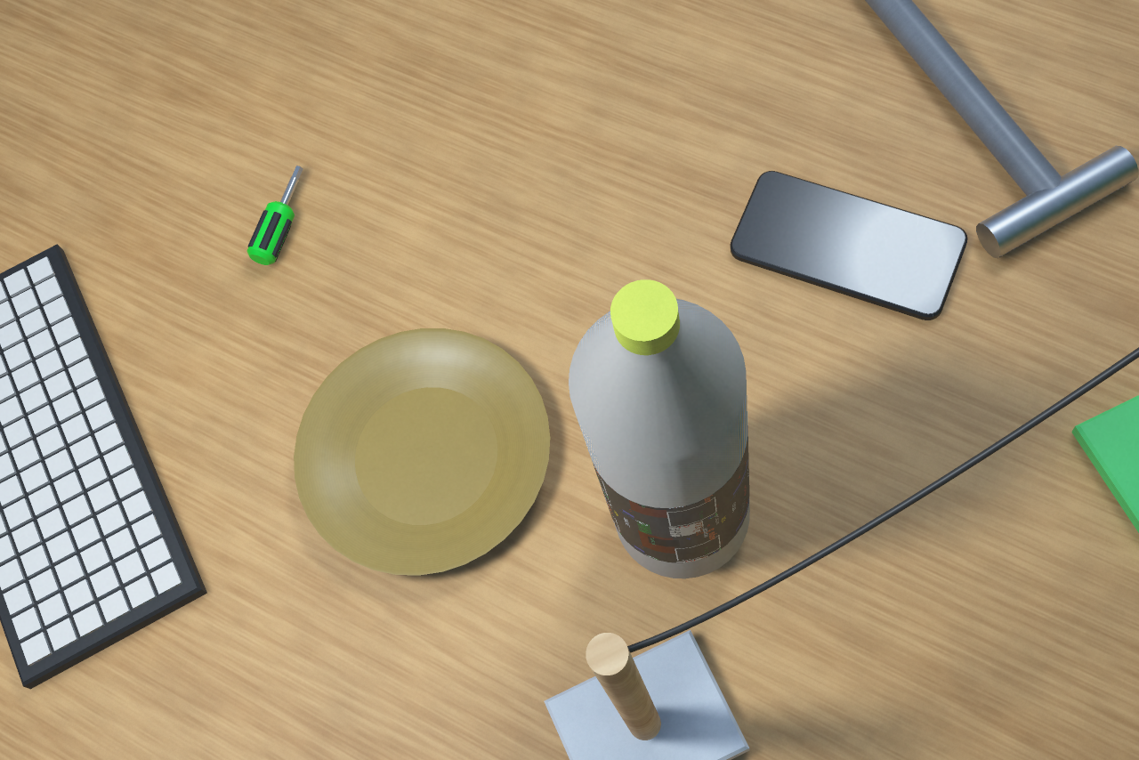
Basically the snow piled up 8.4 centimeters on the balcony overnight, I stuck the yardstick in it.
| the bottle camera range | 64.6 centimeters |
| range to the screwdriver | 98.7 centimeters |
